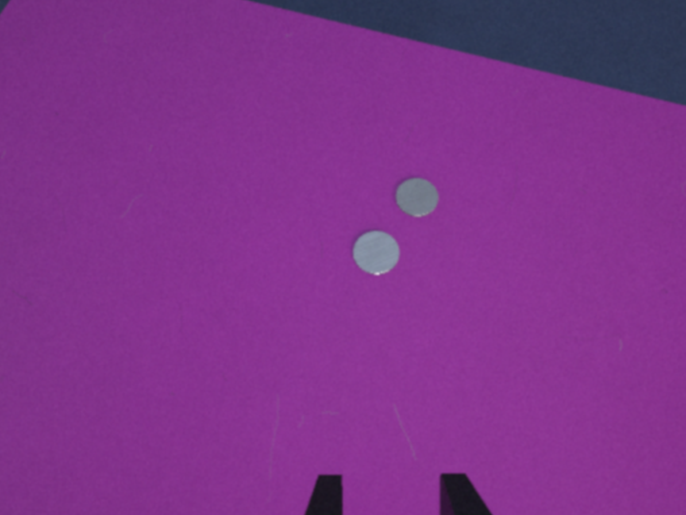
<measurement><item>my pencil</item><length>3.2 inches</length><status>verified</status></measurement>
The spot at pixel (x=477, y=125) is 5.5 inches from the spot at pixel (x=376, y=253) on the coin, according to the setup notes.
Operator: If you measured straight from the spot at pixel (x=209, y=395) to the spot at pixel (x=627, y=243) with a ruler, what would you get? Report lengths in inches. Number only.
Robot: 12.5
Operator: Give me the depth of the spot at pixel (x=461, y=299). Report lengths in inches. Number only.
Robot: 18.2
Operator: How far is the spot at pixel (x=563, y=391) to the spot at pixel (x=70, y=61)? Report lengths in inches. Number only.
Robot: 18.9
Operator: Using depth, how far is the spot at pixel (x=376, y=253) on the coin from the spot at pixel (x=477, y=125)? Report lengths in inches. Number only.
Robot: 5.5
